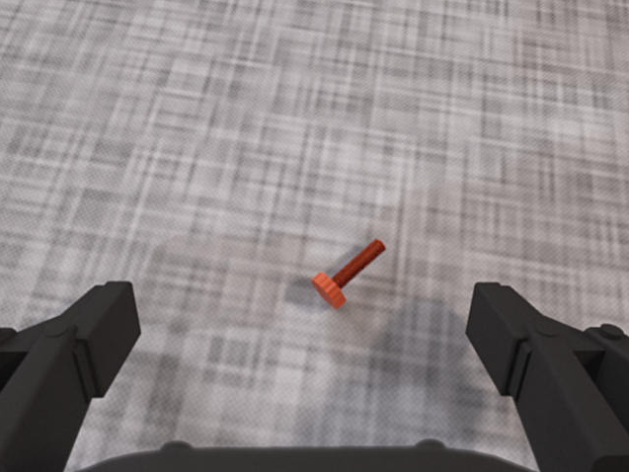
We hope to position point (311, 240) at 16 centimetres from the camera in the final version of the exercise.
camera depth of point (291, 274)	13.4 centimetres.
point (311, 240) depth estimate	13.8 centimetres.
